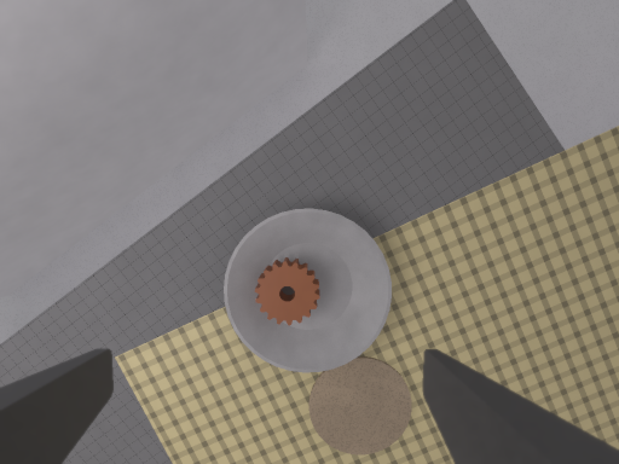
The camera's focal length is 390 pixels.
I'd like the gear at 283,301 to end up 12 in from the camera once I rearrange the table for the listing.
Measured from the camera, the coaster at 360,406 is 15 in away.
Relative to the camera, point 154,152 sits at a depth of 39 in.
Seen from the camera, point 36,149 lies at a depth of 25 in.
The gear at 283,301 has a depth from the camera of 13 in.
